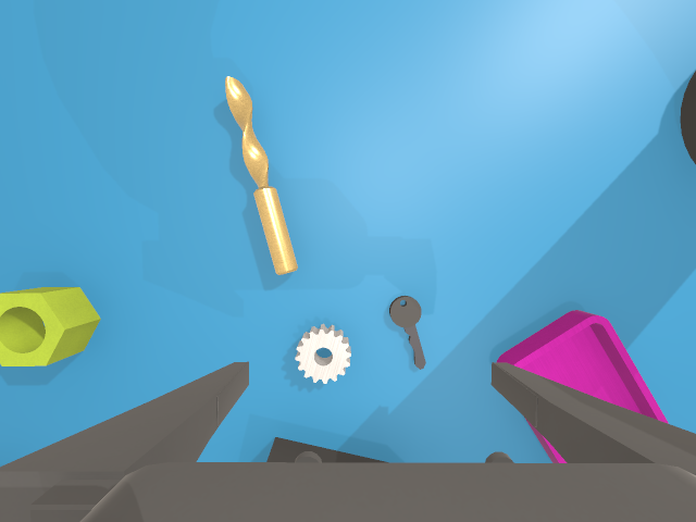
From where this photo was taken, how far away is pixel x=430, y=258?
About 15.7 cm
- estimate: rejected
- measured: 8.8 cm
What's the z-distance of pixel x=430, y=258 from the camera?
8.8 cm
